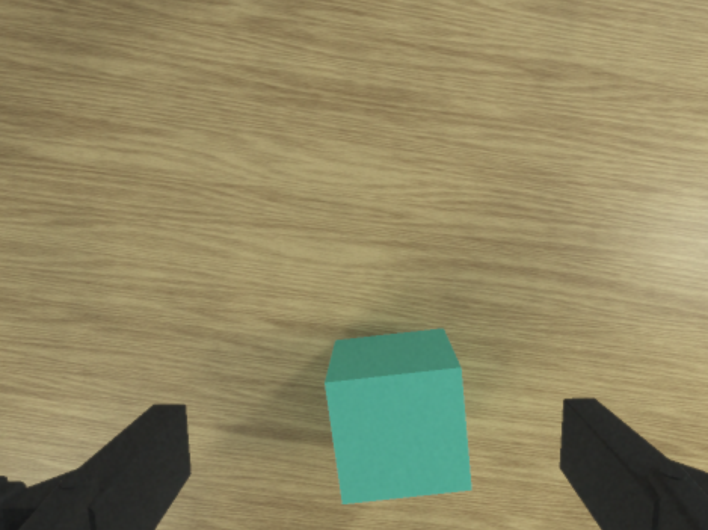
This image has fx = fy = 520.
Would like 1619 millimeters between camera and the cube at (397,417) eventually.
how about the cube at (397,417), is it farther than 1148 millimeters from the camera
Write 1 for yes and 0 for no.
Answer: 0
